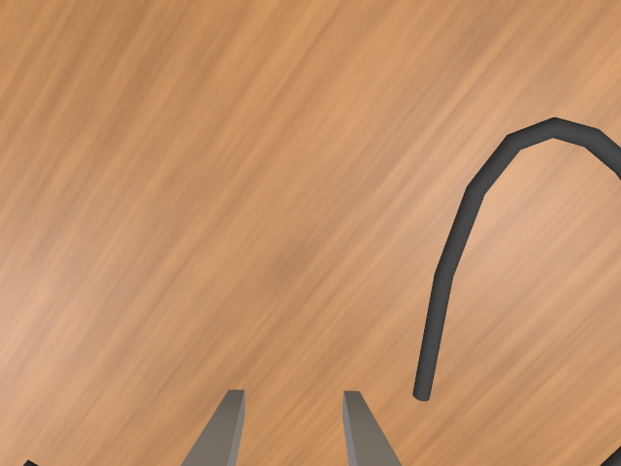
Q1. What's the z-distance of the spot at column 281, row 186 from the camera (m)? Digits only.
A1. 0.126

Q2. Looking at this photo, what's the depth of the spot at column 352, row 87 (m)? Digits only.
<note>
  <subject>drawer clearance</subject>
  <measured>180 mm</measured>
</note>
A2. 0.119

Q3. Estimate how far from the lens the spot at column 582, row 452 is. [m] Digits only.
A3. 0.15

